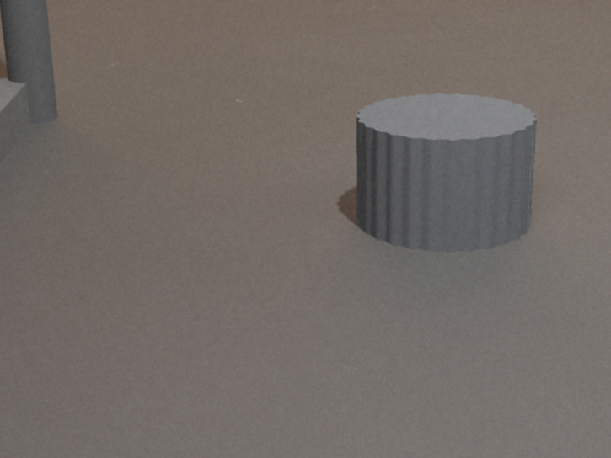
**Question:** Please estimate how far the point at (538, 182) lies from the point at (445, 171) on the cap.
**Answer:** Straight line: 0.055 m.

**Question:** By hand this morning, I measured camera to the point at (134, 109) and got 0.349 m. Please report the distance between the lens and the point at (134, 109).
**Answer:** You said it's 0.349 m.

